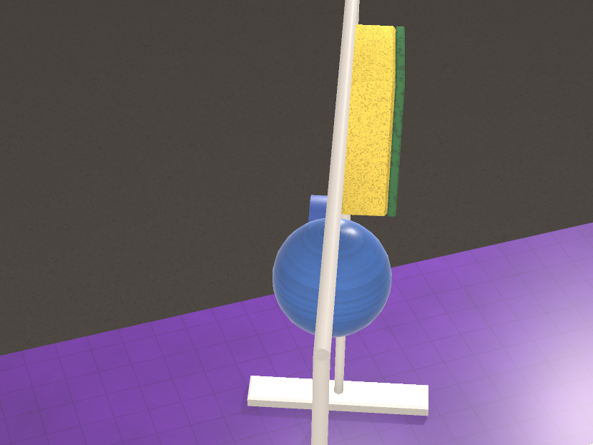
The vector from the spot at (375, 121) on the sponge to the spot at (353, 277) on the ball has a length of 0.176 m.
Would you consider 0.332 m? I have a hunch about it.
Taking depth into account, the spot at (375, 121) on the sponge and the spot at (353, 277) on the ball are 0.176 m apart.
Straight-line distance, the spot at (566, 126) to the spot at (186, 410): 1.82 m.
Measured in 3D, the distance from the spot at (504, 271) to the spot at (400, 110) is 0.534 m.
